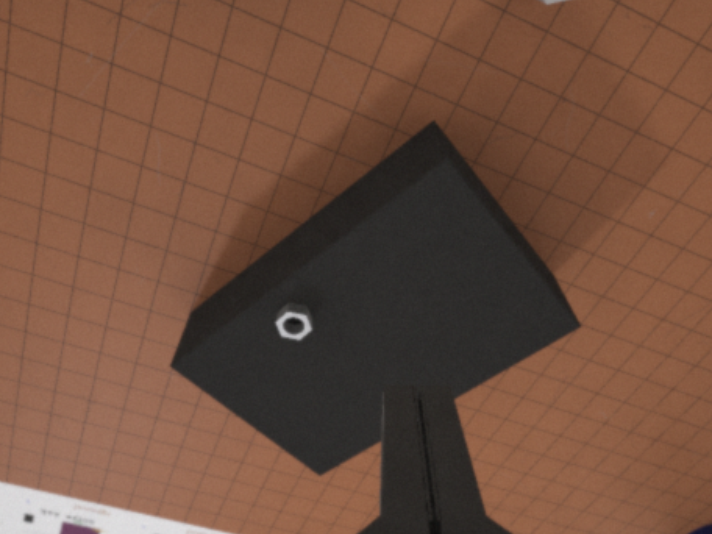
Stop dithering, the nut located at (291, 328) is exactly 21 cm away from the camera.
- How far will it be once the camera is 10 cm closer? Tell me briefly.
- That would be 11 cm.
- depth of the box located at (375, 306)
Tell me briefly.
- In camera coordinates, the box located at (375, 306) has a depth of 20.9 cm.
